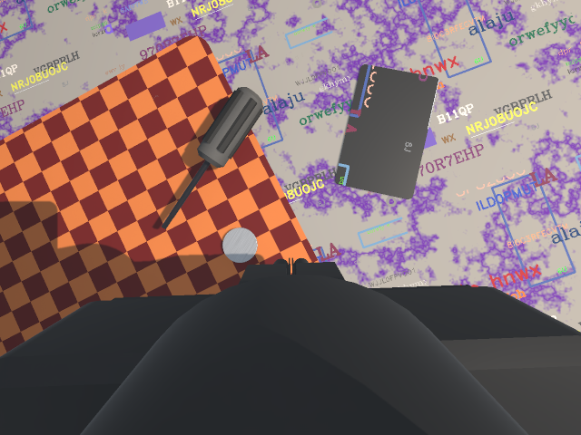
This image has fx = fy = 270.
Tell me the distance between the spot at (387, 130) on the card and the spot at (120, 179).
19.5 centimeters
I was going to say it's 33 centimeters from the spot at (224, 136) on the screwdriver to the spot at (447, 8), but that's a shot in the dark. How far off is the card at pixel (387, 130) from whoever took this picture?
18.6 centimeters
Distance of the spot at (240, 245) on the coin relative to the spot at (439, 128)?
16 centimeters
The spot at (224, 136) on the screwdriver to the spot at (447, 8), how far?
17.6 centimeters
